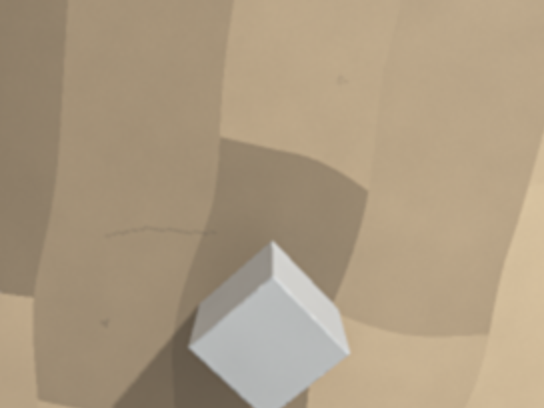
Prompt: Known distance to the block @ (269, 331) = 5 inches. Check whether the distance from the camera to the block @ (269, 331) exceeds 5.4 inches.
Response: No.

